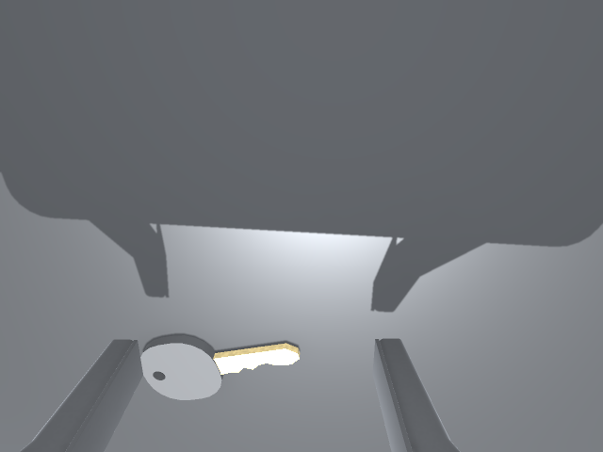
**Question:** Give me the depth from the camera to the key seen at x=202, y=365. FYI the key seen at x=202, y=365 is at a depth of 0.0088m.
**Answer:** It looks closer to 0.125m, so I'd double-check that 0.0088m.

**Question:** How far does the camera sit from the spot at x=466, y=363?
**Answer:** 0.121m

